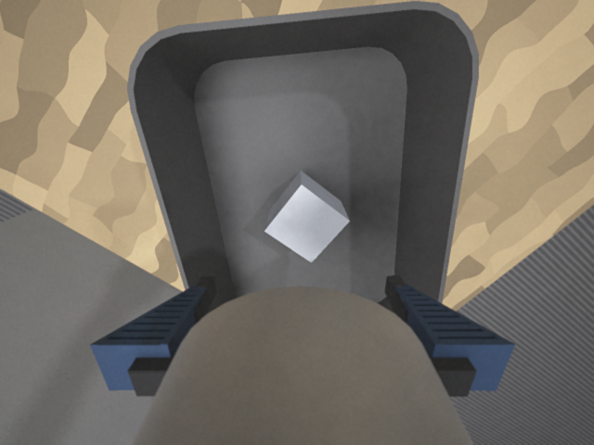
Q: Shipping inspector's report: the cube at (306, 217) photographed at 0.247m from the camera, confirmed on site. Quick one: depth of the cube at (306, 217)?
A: 0.247m.
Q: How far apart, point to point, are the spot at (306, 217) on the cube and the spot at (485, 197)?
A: Roughly 0.21m.
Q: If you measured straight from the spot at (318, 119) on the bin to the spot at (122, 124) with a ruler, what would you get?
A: Roughly 0.197m.
